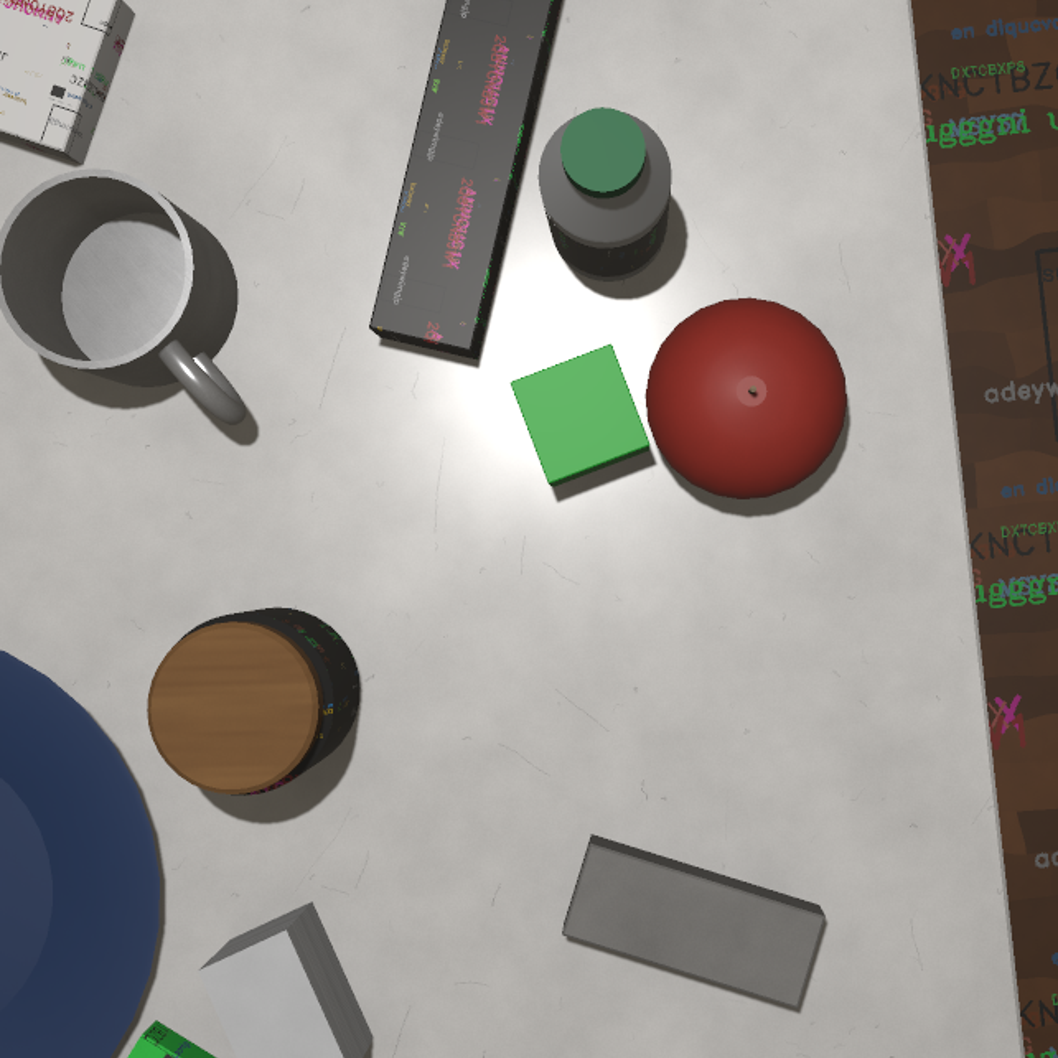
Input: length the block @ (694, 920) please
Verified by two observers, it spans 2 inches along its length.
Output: 2 inches
